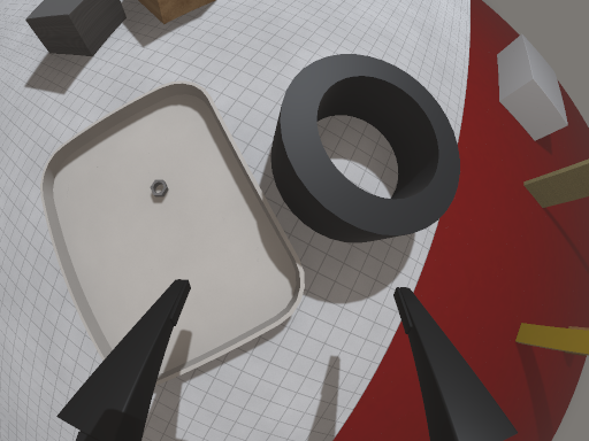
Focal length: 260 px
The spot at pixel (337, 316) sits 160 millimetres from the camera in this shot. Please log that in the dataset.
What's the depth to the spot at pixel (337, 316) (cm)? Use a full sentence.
Measured from the camera, the spot at pixel (337, 316) is 16 centimeters away.
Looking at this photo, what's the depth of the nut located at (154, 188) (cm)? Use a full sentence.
The nut located at (154, 188) sits 14.7 centimeters from the camera.
